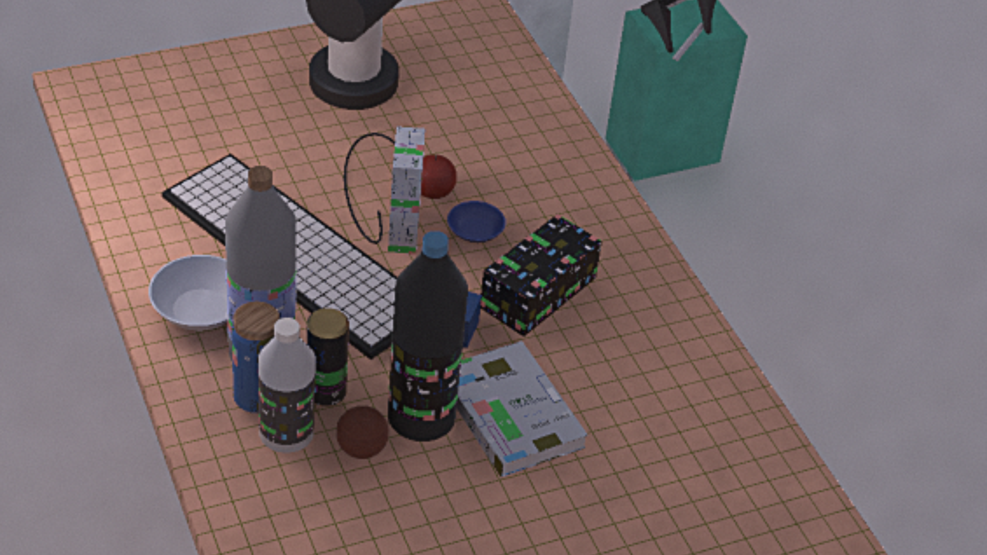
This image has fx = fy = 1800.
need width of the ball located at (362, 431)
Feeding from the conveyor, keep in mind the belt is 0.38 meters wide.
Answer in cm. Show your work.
Distance from the camera ≈ 222.1 cm
Edges: (344, 450), (379, 414)
Size in the image = √((379 - 344)² + (450 - 414)²) = 50 px
True size = distance from the camera · size in the image / focal length = 222.1 · 50 / 1800 = 6.2 cm
